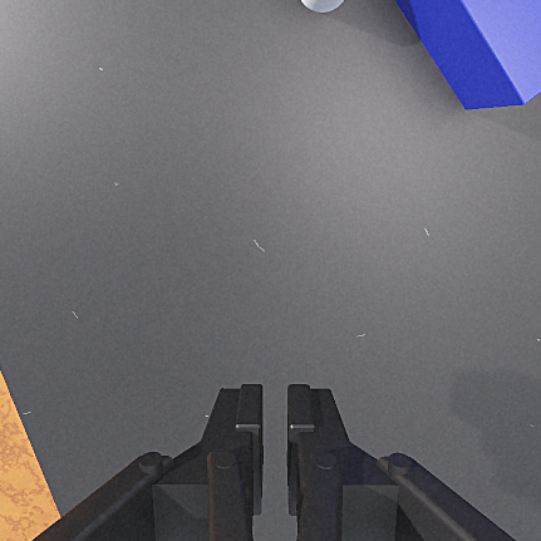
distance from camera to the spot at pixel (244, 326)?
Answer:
24 cm.
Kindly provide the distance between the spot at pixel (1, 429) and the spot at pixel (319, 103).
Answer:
130.2 cm.
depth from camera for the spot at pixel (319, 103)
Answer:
21.1 cm.
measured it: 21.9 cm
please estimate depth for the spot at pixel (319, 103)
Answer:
21.9 cm.
